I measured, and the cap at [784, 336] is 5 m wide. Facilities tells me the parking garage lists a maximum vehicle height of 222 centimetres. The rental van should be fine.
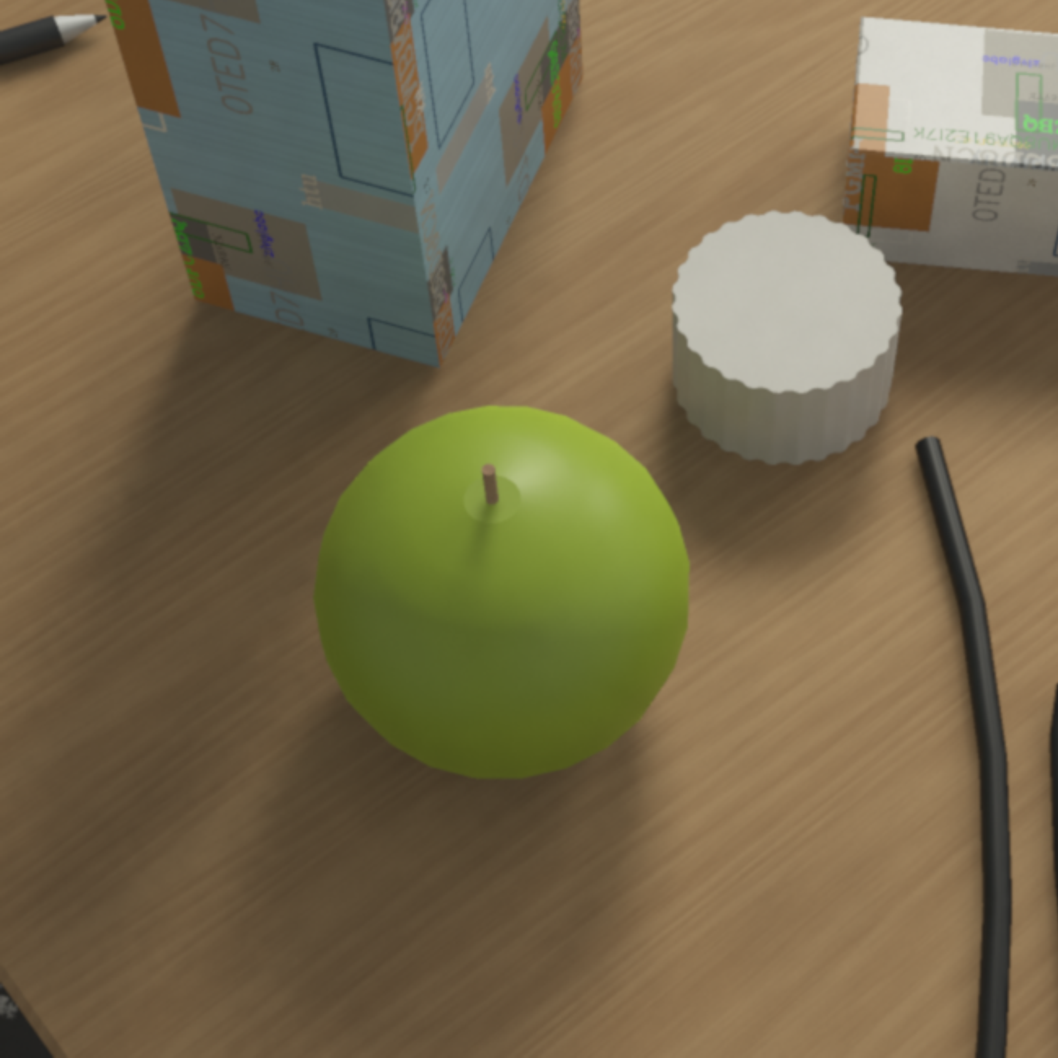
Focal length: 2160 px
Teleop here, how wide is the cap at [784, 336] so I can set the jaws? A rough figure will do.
It looks closer to 5 centimetres, so I'd double-check that 5 m.

